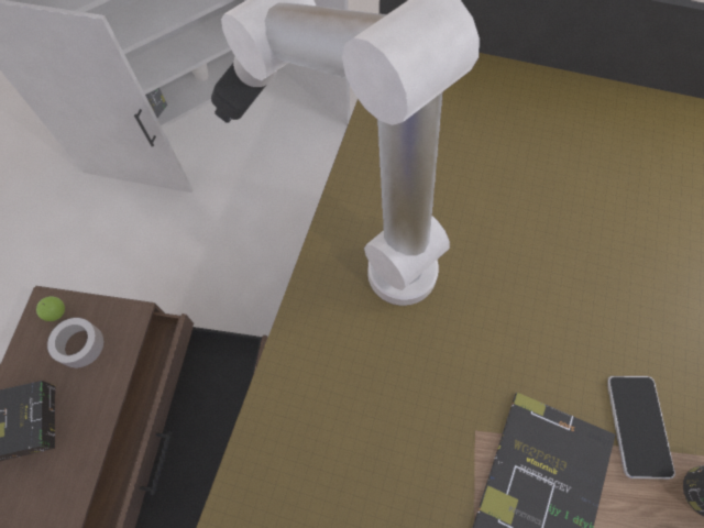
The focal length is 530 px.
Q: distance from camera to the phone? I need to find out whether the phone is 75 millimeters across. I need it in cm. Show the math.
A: Physical span ≈ 7.8 cm
Edges: (616, 432), (663, 422)
Span in pixels = √((663 − 616)² + (432 − 422)²) = 48 px
Depth = focal length × physical span ÷ span in pixels = 530 × 7.8 ÷ 48 = 86.1 cm
